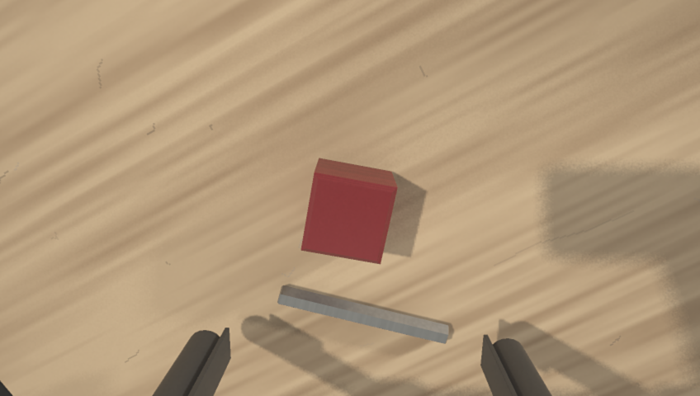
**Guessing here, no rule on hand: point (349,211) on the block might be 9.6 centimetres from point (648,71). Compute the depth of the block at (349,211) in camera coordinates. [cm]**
11.7 centimetres.

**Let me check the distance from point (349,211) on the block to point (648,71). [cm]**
8.9 centimetres.

